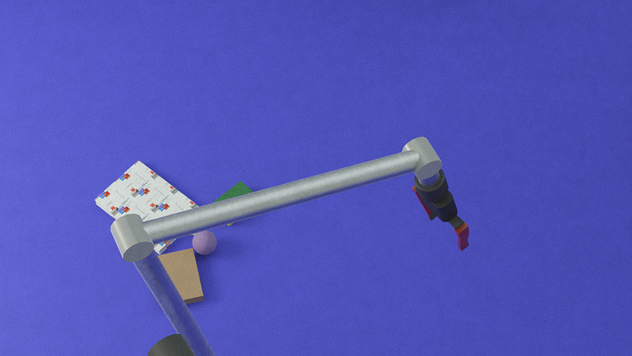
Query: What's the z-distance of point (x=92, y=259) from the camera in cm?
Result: 280 cm.
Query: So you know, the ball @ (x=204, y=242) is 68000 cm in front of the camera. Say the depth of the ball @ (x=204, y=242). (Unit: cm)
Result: I think there's been a mix-up: it looks like 276 cm, not 68000 cm.
